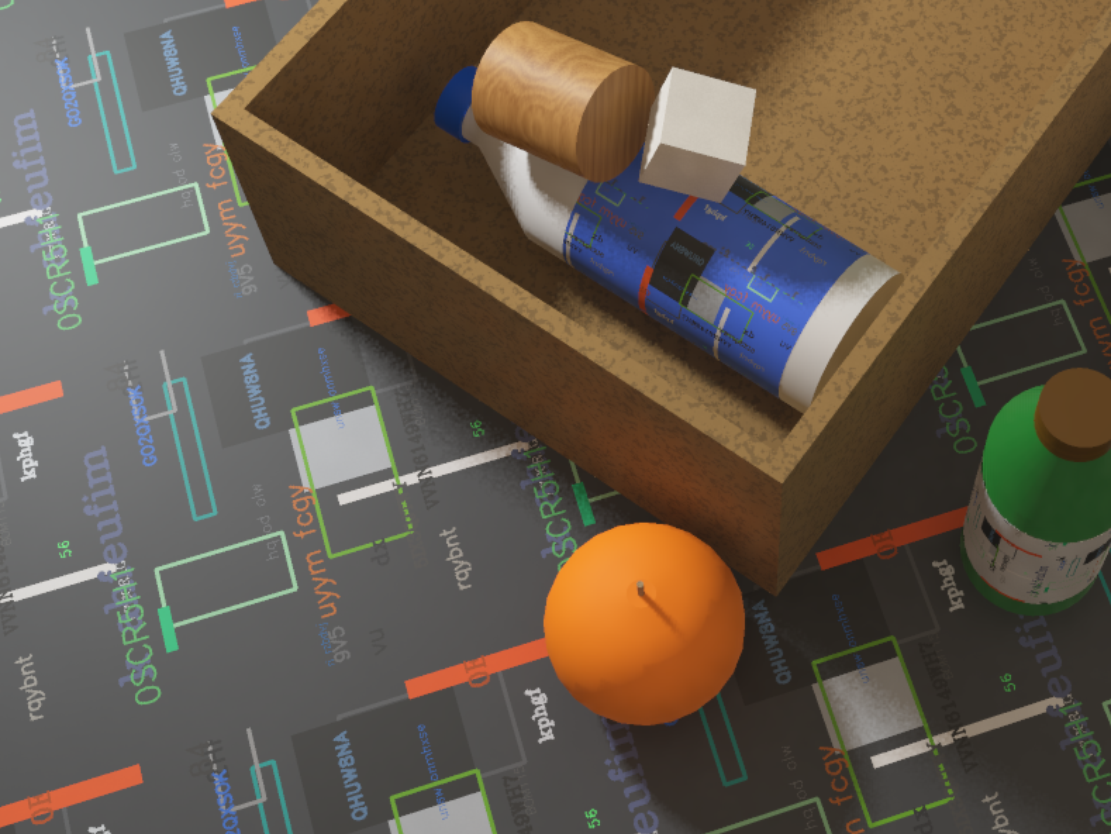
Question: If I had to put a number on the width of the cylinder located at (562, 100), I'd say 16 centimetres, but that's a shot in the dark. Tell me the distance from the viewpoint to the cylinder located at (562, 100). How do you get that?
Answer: Physical span ≈ 4.6 cm
Edges: (538, 156), (587, 45)
Span in pixels = √((587 - 538)² + (156 - 45)²) = 121 px
Focal length ≈ 2100 px
Distance = focal length × physical span / span in pixels = 2100 × 4.6 / 121 = 79.8 cm
